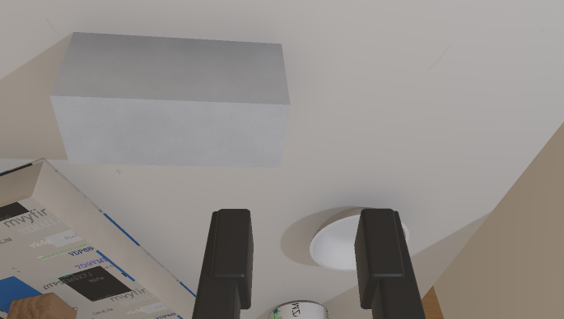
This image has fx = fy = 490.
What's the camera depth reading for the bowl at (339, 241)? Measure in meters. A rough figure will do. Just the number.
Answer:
0.43
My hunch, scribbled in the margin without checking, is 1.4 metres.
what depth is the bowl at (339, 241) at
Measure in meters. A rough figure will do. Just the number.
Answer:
0.43
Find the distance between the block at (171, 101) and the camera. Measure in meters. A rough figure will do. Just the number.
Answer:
0.24
